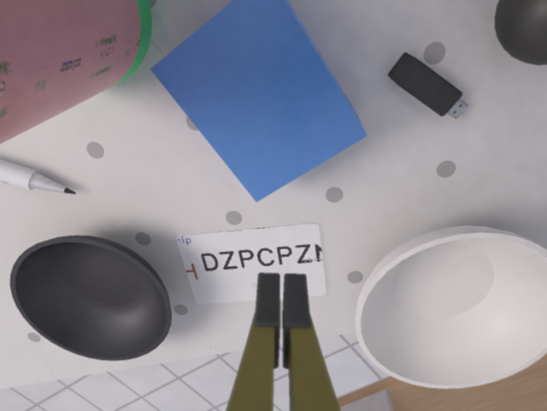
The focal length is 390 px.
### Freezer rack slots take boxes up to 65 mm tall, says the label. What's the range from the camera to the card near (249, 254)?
238 mm

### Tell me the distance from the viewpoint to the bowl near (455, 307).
243 mm

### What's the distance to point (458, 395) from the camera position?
1483 mm

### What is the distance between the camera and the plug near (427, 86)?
178 mm

